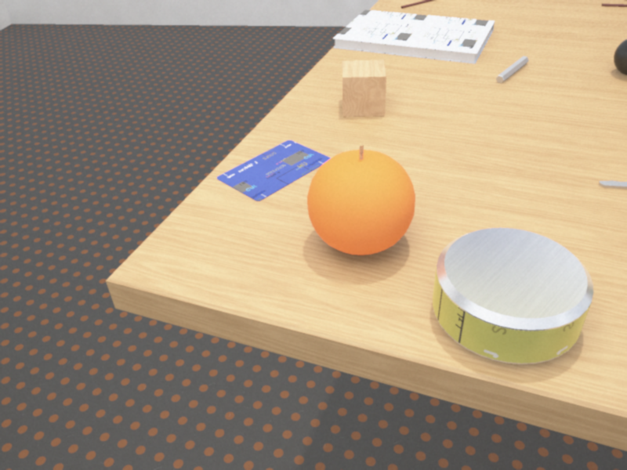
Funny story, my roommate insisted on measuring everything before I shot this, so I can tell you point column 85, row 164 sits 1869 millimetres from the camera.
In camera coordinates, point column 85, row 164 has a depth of 1869 millimetres.
